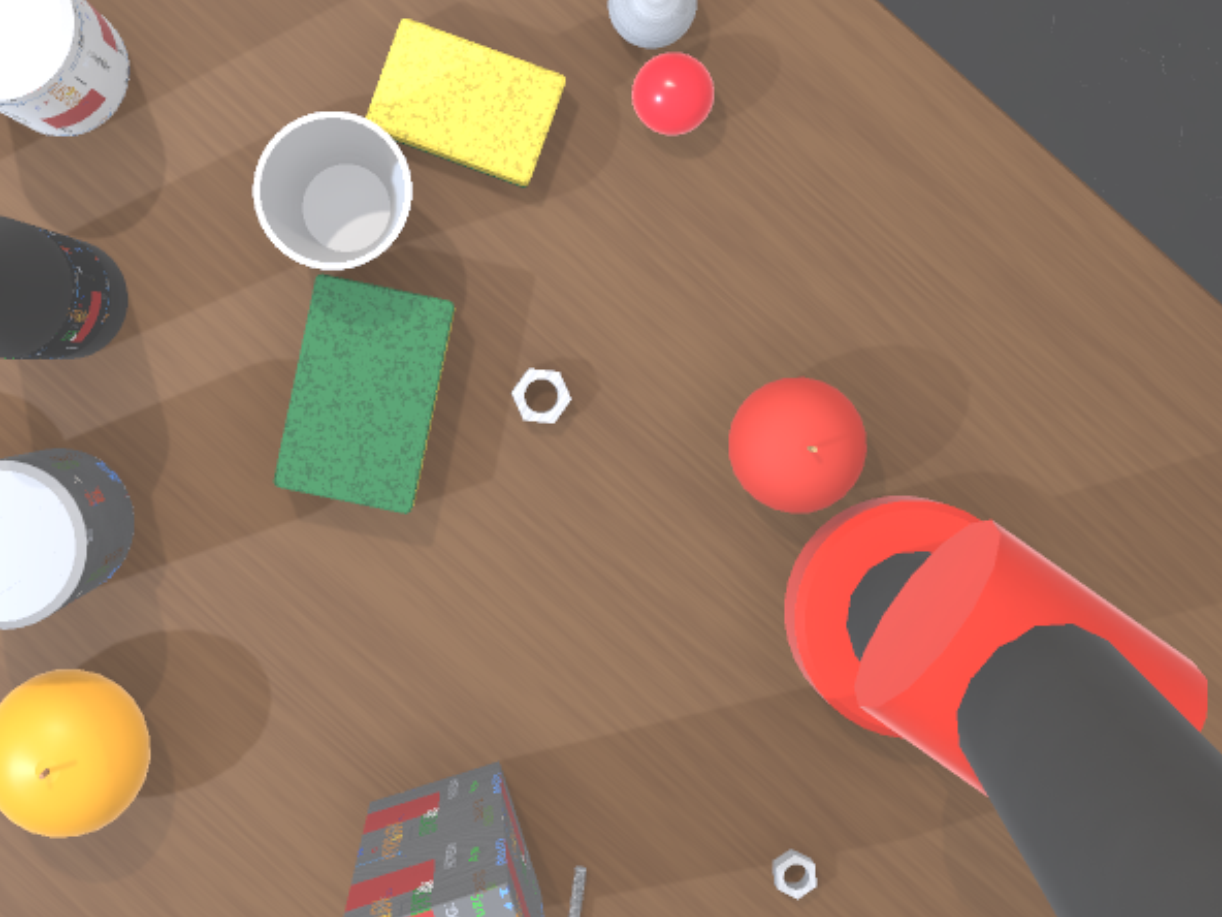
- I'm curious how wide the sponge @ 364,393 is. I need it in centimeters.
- 6.7 cm.
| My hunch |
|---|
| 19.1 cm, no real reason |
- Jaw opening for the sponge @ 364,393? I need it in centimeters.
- 6.7 cm.
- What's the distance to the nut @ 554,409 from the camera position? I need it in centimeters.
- 81.2 cm.
